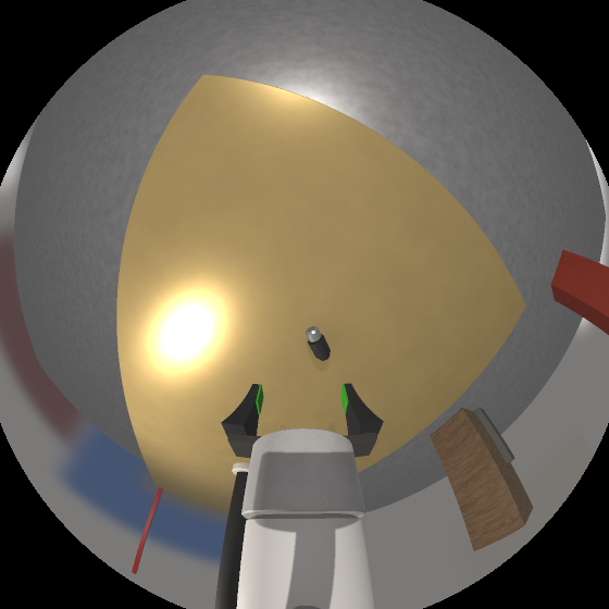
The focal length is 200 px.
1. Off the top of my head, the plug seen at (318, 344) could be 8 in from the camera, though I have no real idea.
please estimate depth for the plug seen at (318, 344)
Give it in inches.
8.5 in
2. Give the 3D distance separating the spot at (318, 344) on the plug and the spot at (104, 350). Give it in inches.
75.8 in
